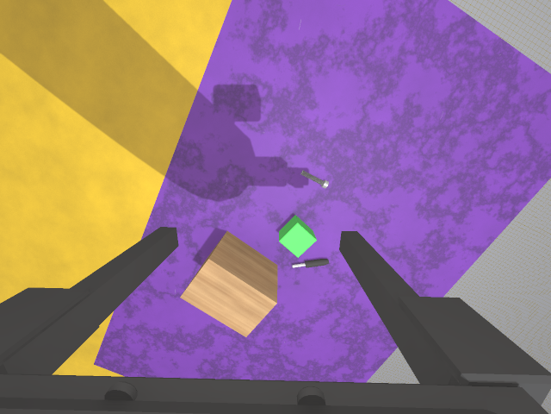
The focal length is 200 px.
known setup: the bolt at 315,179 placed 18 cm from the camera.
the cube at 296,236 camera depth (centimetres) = 17.5
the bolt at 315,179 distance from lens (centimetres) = 18
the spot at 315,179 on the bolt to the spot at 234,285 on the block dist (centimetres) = 11.1
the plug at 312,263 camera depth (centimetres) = 20.1
